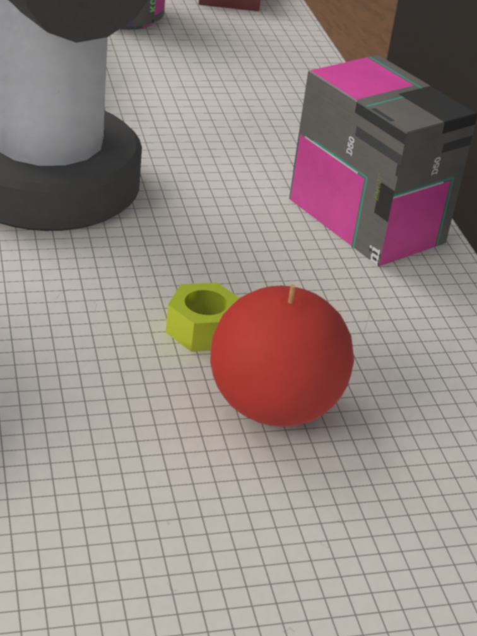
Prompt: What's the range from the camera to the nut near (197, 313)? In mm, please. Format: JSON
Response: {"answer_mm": 678}

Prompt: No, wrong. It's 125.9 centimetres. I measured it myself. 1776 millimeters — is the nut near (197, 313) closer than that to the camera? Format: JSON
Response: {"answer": true}

